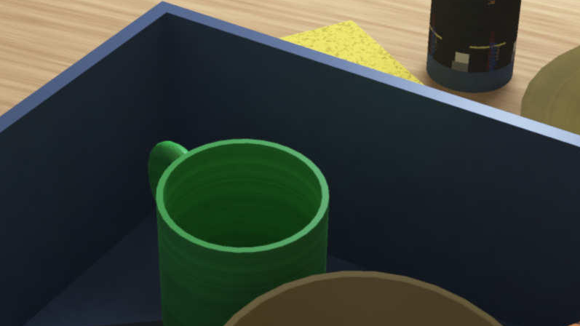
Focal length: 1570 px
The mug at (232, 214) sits 76 centimetres from the camera.
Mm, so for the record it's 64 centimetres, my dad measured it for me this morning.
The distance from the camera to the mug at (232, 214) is 64 centimetres.
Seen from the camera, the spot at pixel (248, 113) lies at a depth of 69 centimetres.
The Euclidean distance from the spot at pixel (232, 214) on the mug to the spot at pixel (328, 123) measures 6 centimetres.
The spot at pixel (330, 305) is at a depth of 55 centimetres.
